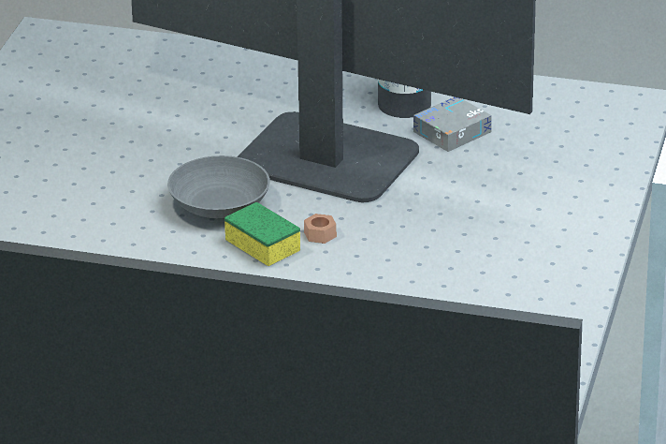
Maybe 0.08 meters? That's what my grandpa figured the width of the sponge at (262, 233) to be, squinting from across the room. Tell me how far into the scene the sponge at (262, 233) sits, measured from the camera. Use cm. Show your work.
Physical span: about 6.5 cm
Edges: (250, 254), (274, 213)
Span in pixels = sqrt((274 - 250)^2 + (254 - 213)^2) = 48 px
Focal length: about 2810 px
Distance from the camera = focal length * physical span / span in pixels = 2810 * 6.5 / 48 = 380.5 cm
